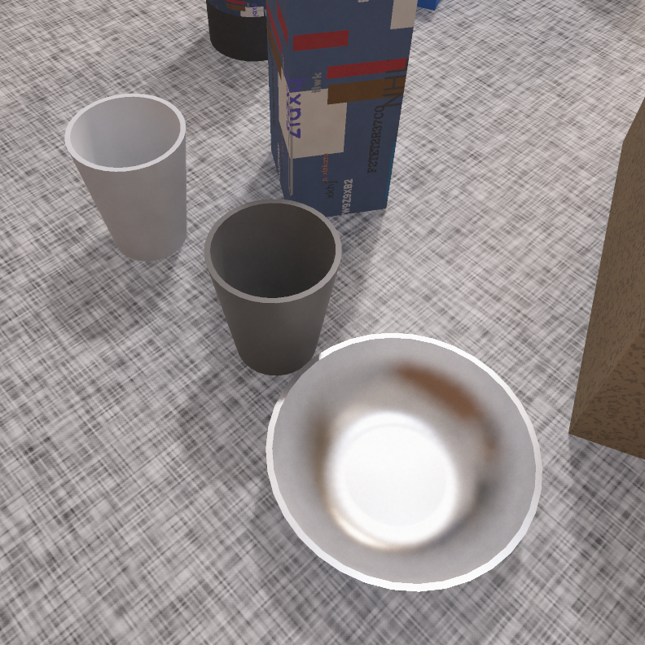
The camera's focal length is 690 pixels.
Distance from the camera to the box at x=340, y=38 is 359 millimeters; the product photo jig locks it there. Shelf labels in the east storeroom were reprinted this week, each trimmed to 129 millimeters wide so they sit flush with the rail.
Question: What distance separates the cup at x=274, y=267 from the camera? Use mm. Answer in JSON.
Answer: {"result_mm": 395}

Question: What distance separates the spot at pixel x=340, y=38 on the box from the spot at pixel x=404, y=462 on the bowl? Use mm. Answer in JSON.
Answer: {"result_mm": 224}

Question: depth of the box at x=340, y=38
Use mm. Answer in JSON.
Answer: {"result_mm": 359}

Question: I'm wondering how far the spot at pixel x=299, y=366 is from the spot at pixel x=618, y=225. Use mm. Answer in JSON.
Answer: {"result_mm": 219}

